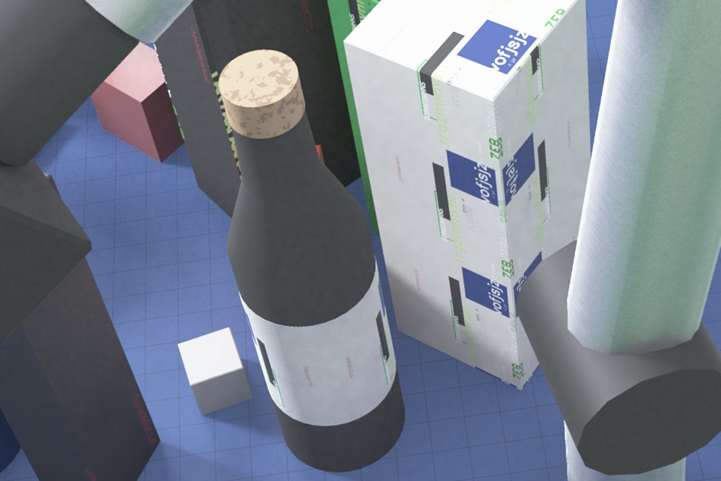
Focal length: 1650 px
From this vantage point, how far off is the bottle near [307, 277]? 664 mm
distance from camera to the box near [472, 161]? 675 mm
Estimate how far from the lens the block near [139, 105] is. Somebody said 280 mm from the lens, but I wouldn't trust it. 883 mm
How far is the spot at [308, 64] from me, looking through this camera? 810 mm
